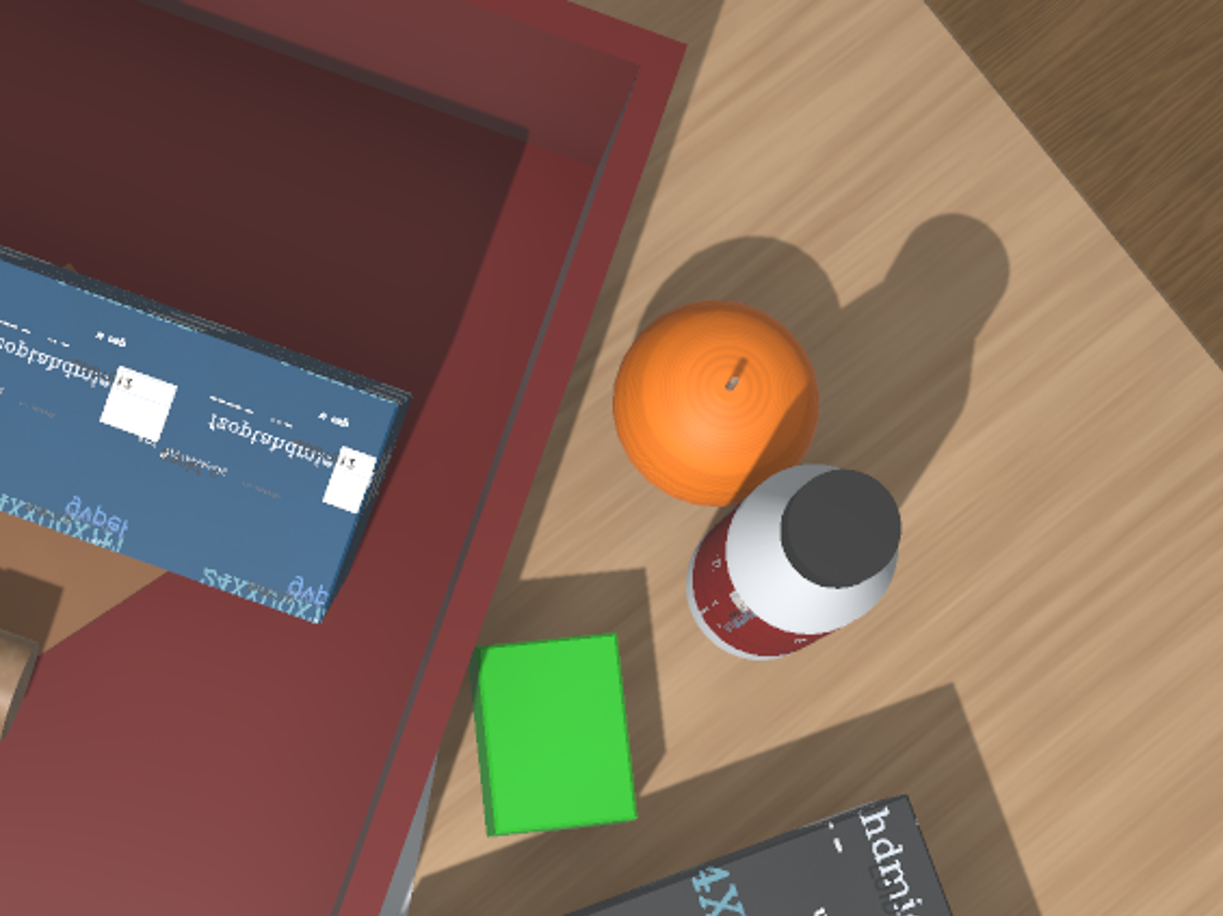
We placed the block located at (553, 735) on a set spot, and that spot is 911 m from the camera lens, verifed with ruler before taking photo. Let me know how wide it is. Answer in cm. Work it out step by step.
911 m can't be right, so I'll go by the picture.
Depth ≈ 91.1 cm
Opposite edges: (476, 742), (627, 726)
Size in the image = √((627 − 476)² + (742 − 726)²) = 152 px
Focal length ≈ 3150 px
True size = depth × size in the image / focal length = 91.1 × 152 / 3150 = 4.4 cm
